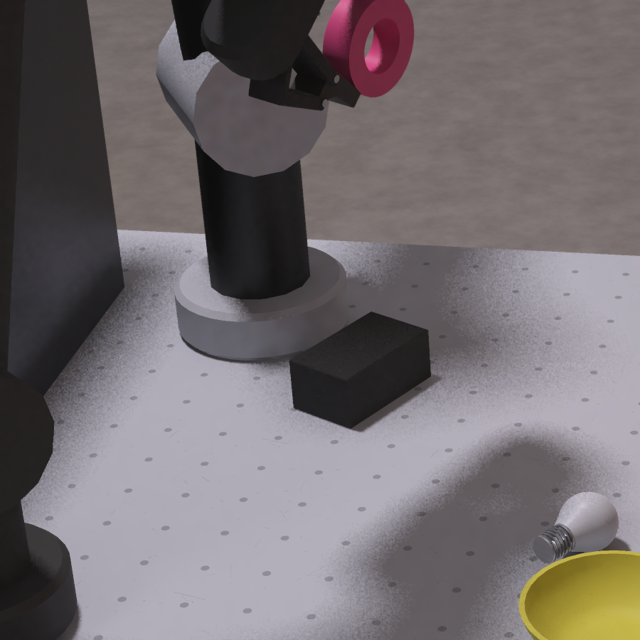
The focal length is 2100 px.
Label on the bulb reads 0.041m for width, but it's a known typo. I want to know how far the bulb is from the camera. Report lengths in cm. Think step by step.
Physical size ≈ 2.9 cm
Edge pixels: (558, 516), (598, 550)
Size in pixels = √((598 − 558)² + (550 − 516)²) = 52 px
Depth = focal length × physical size ÷ size in pixels = 2100 × 2.9 ÷ 52 = 117.1 cm
